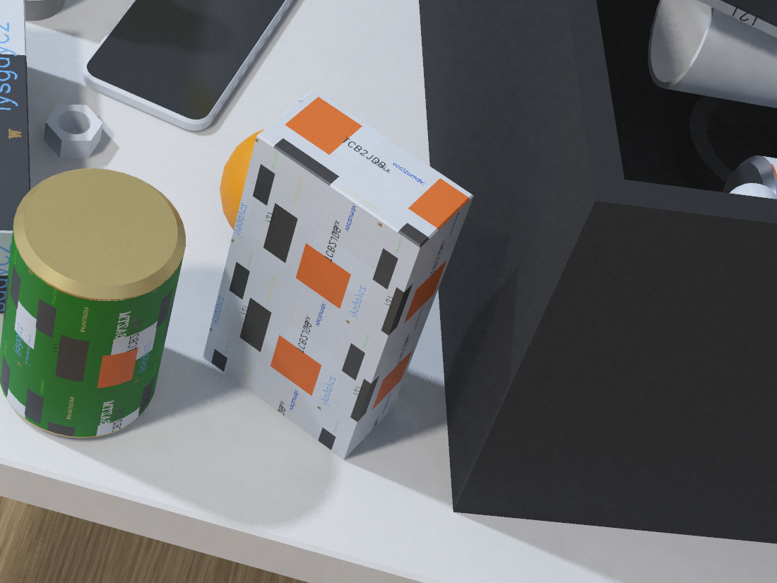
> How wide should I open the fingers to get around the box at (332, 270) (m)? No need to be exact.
roughly 0.09 m
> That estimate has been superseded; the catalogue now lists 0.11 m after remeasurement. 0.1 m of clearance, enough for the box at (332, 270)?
no
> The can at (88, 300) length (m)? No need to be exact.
roughly 0.15 m
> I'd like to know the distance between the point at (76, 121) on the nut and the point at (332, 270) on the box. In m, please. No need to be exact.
roughly 0.27 m
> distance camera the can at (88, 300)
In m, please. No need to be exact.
roughly 0.91 m
